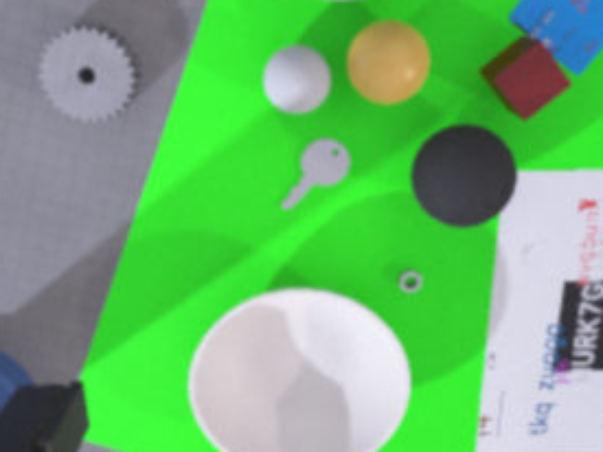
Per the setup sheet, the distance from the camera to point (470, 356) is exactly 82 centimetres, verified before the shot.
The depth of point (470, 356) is 82 centimetres.
